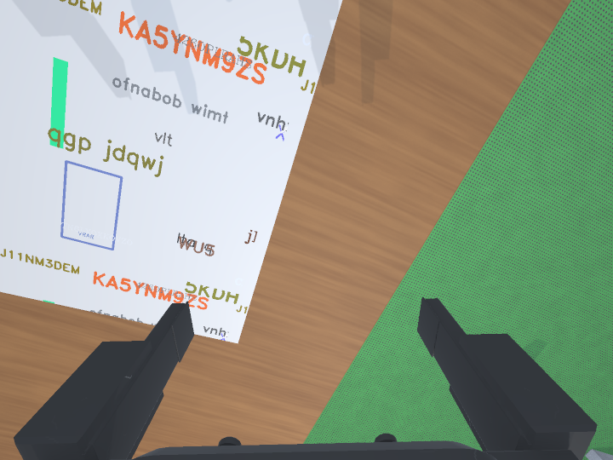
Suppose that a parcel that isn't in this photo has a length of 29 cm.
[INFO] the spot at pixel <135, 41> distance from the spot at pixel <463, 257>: 110.5 cm
